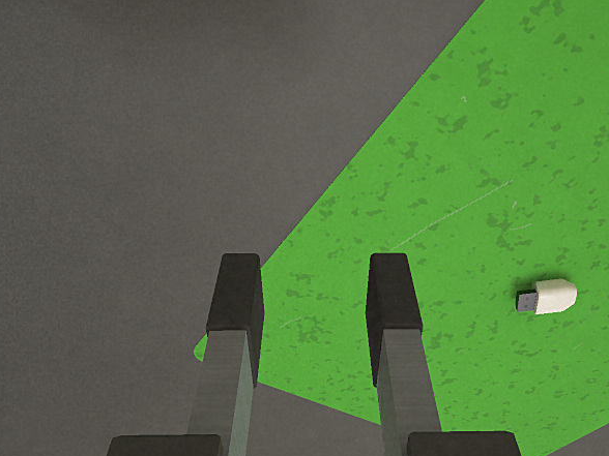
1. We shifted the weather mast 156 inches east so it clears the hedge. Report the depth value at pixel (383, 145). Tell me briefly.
Estimated at 8.1 inches.
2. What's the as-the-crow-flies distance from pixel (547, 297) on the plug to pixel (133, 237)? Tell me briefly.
Just about 8.3 inches.
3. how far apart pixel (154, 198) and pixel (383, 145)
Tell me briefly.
4.1 inches
